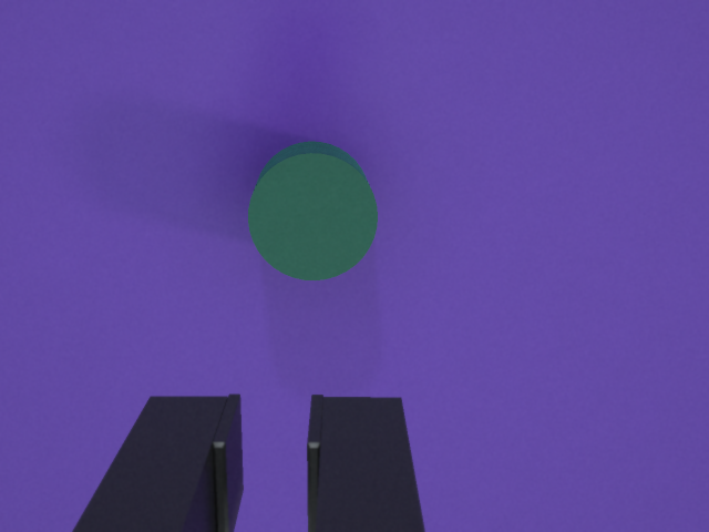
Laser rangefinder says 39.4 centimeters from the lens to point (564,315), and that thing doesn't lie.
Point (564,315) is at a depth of 39.4 centimeters.
